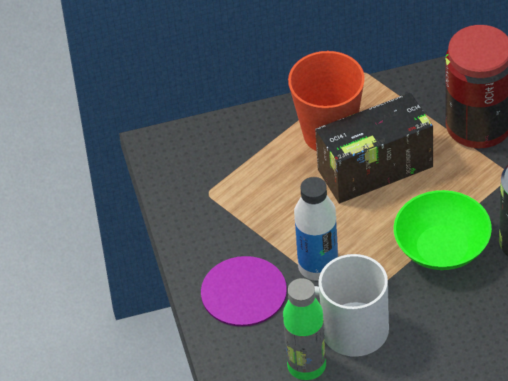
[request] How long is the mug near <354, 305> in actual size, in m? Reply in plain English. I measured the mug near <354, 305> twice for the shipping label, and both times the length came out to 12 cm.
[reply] From what you told me, 0.12 m.
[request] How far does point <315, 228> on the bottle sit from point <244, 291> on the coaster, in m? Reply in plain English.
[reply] 0.13 m
